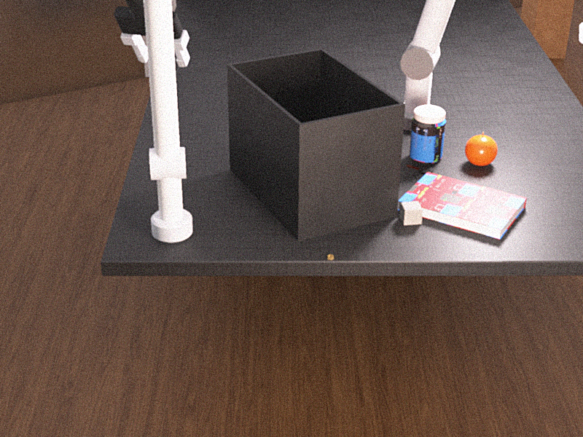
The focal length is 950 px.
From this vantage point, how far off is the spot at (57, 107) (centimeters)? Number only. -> 377
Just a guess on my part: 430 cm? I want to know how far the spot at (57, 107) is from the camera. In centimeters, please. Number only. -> 377
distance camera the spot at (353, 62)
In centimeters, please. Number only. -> 239
